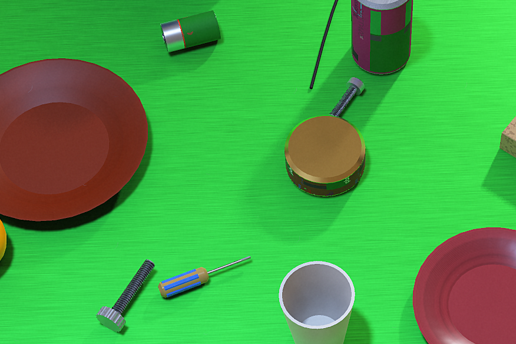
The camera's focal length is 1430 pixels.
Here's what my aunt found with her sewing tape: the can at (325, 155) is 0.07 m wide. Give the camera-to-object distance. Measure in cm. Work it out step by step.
True span ≈ 7.0 cm (given)
Opposite edges: (285, 155), (364, 155)
Span in pixels = 364 - 285 = 79 px
Depth = focal length × true span / span in pixels = 1430 × 7.0 / 79 = 126.7 cm
